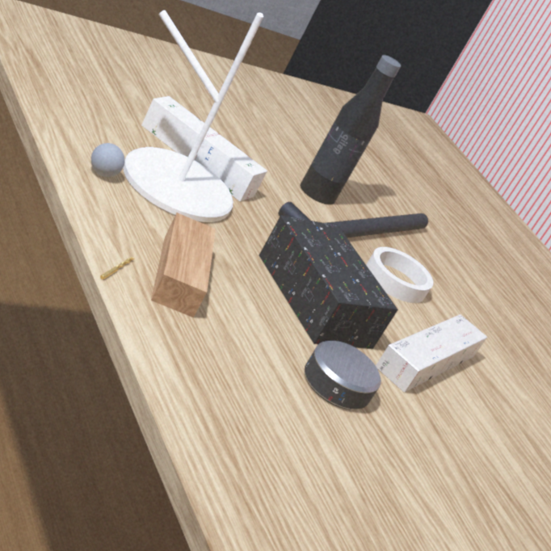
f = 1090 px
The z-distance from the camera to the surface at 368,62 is 3.402m.
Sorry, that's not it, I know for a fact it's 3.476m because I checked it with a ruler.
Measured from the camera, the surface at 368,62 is 3.476m away.
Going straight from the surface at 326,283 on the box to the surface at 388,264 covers 0.298m.
